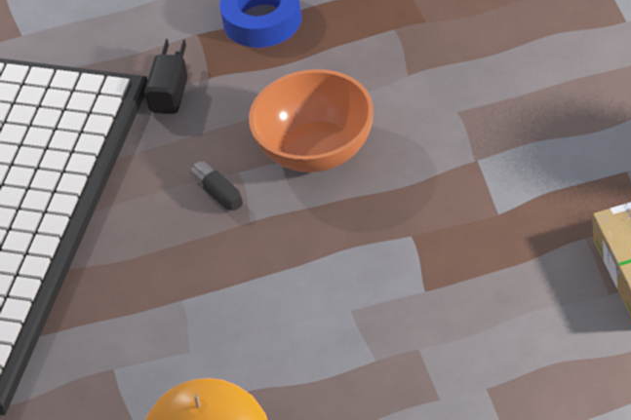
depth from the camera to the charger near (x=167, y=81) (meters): 1.97
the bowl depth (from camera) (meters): 1.96
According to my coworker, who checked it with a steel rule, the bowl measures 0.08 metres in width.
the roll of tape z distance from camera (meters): 1.9
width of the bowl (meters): 0.08
